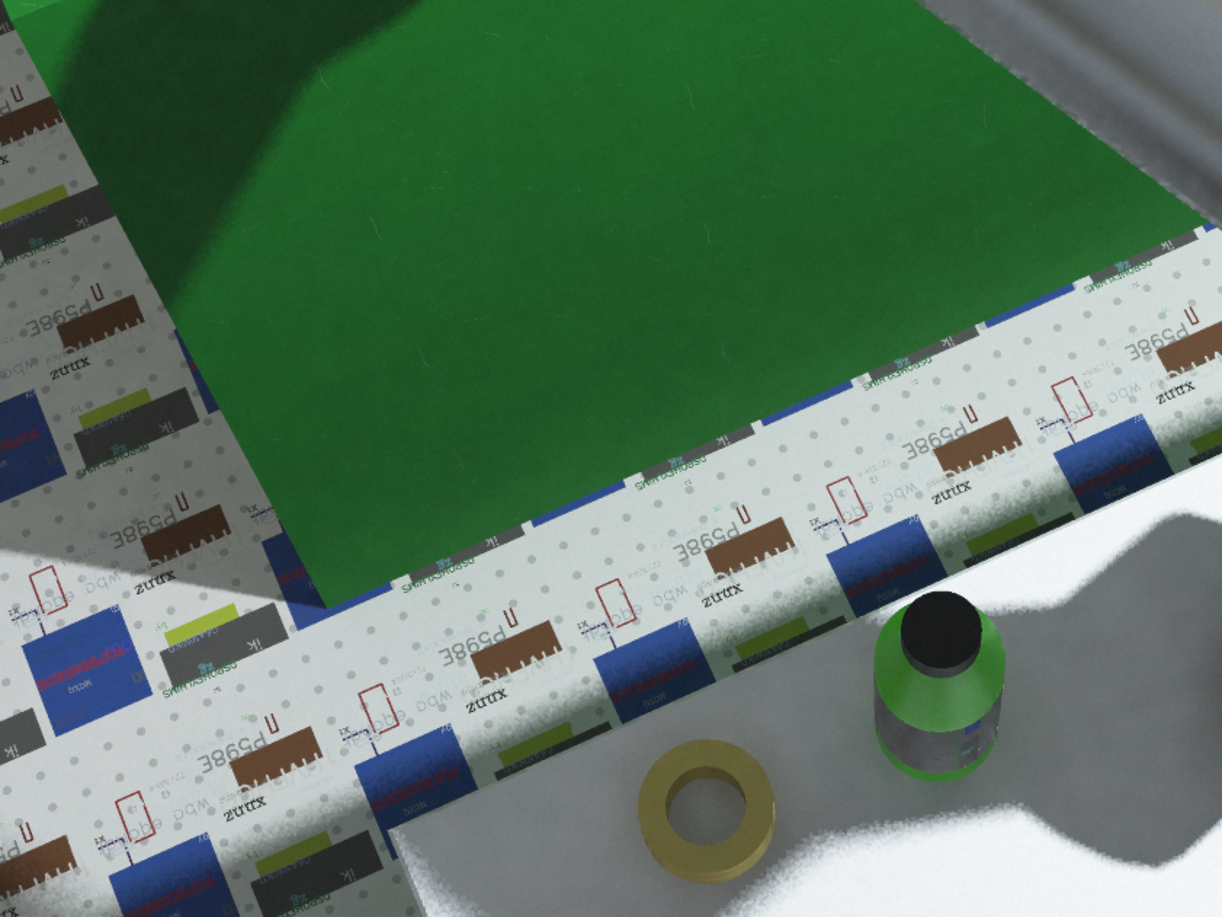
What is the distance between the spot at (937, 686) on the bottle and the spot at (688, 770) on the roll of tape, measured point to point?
0.13 meters.
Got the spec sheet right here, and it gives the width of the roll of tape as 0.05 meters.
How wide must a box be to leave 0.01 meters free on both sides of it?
0.07 meters.
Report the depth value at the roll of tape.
1.2 meters.
